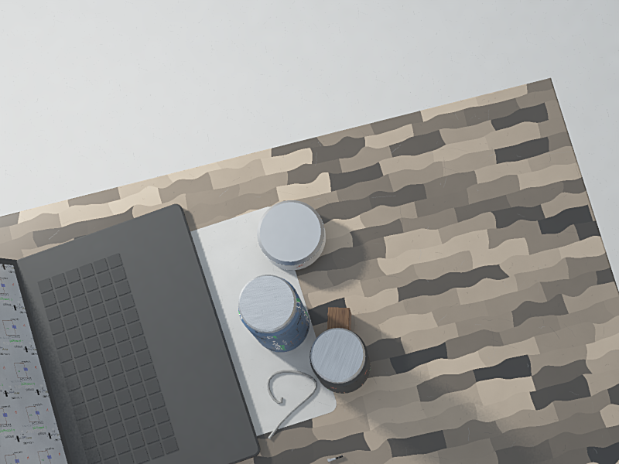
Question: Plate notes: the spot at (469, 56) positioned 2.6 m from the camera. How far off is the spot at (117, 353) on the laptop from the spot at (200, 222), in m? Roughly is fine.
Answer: 0.2

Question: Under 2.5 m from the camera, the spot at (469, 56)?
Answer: Nope.

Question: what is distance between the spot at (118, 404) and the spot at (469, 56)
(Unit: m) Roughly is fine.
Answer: 1.4

